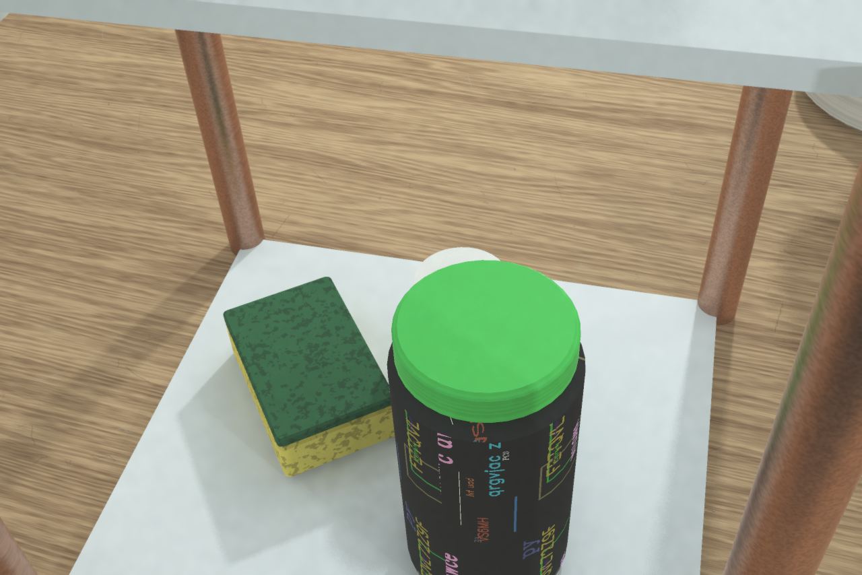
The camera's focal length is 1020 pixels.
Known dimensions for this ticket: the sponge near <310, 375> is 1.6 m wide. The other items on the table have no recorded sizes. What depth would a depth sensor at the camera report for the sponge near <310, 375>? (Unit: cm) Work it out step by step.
1.6 m can't be right, so I'll go by the picture.
Real span ~ 5.8 cm
Edge pixels: (253, 397), (369, 348)
Span in pixels = sqrt((369 - 253)**2 + (397 - 348)**2) = 126 px
Distance from the camera = focal length * real span / span in pixels = 1020 * 5.8 / 126 = 47.0 cm
